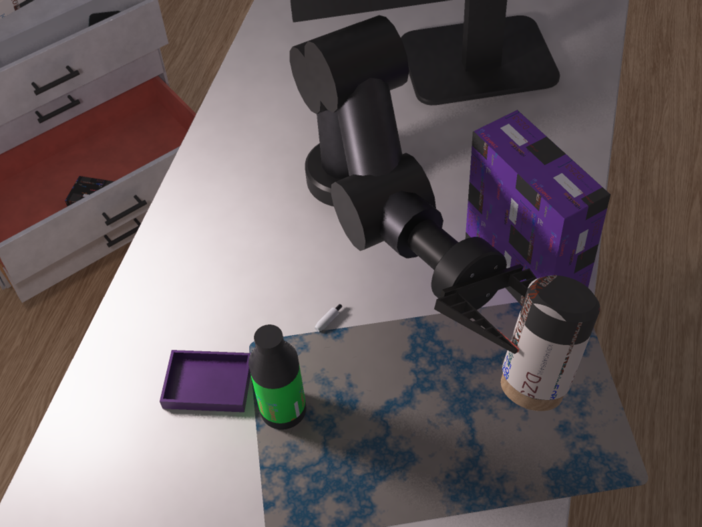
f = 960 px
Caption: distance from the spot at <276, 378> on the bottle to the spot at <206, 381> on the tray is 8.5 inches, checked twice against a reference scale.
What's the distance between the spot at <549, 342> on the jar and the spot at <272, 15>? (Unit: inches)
48.3
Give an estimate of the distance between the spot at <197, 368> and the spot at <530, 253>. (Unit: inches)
22.7
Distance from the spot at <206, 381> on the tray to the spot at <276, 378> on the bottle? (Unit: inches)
8.5
